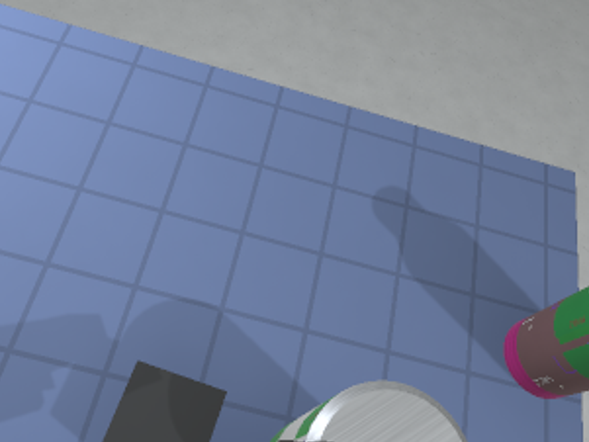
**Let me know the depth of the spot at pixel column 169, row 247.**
34.5cm

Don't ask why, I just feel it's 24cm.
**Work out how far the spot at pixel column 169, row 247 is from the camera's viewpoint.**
34.5cm

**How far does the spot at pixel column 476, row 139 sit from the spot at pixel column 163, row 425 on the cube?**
137.4cm

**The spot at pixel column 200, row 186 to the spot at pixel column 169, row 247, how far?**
4.7cm

